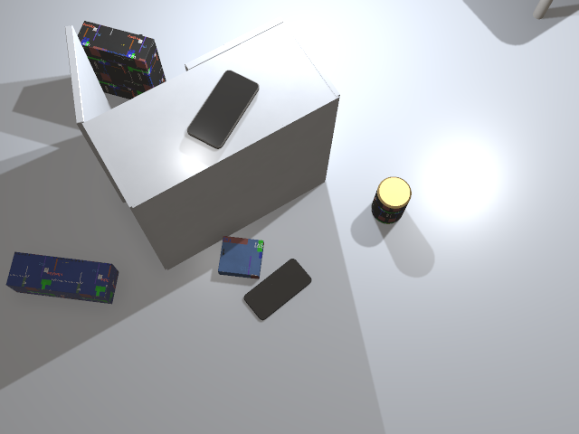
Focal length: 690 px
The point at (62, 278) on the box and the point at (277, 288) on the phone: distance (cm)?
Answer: approx. 45 centimeters
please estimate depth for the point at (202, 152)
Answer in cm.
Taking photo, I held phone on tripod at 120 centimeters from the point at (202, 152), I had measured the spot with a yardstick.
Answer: 120 centimeters
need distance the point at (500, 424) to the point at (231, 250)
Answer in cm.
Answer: approx. 67 centimeters
